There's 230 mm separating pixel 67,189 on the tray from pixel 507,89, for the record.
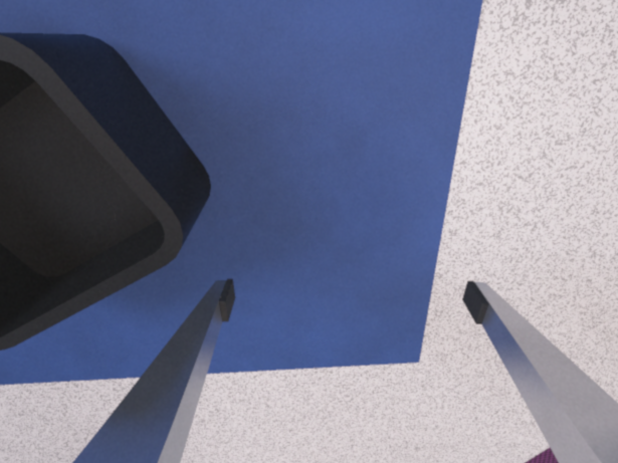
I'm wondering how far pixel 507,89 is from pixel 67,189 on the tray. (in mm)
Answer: 230 mm.
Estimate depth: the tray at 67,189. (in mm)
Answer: About 180 mm.
